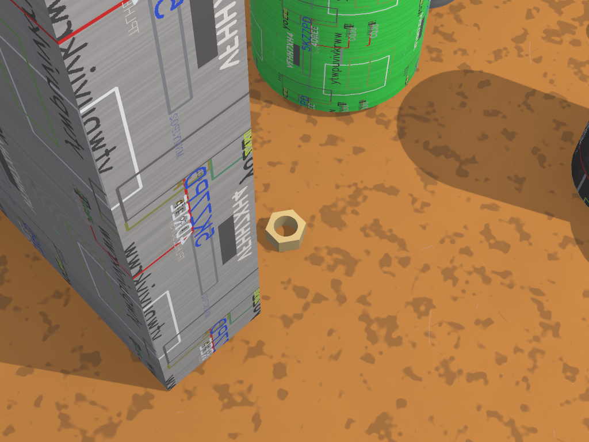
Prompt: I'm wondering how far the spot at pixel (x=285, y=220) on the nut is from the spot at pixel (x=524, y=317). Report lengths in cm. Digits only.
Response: 11.3

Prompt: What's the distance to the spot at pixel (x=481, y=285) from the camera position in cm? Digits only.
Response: 39

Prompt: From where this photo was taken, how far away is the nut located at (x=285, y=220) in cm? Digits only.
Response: 40.1

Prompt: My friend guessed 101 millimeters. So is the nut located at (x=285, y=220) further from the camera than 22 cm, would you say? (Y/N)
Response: Y.

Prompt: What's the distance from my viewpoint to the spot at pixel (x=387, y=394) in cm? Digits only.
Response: 36.3

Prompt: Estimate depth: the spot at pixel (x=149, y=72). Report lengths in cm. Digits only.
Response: 21.4

